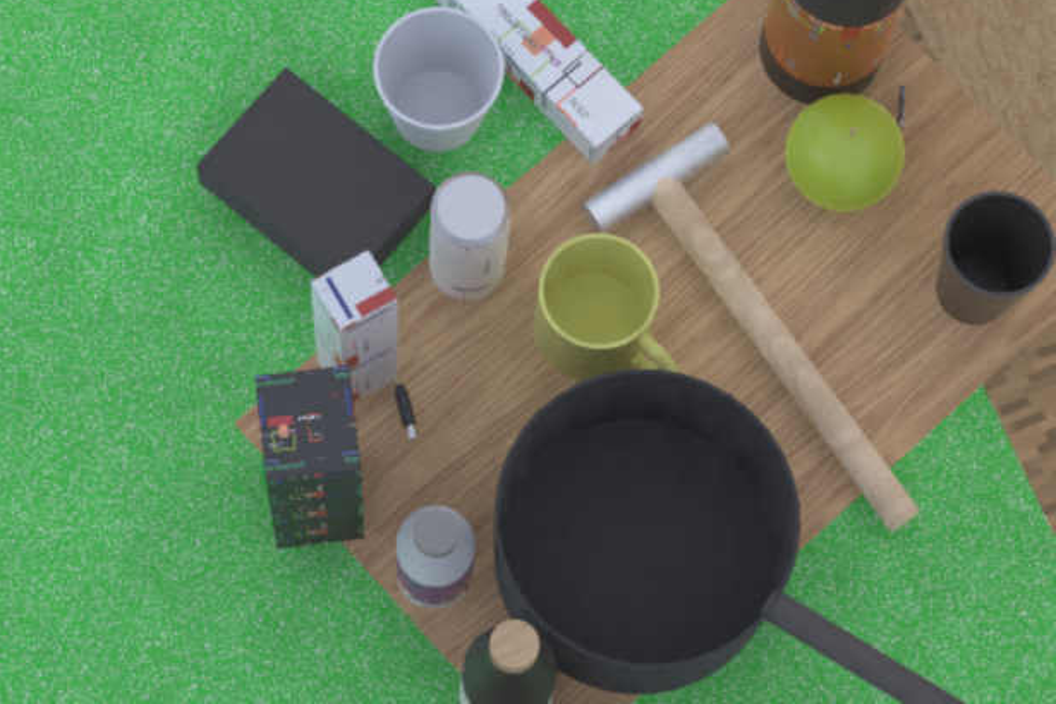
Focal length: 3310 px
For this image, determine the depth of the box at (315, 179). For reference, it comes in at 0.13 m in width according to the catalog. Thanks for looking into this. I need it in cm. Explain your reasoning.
Actual size ≈ 13.0 cm (your figure)
Edges: (271, 239), (362, 127)
Size in pixels = √((362 − 271)² + (239 − 127)²) = 144 px
Depth = focal length × actual size ÷ size in pixels = 3310 × 13.0 ÷ 144 = 298.8 cm
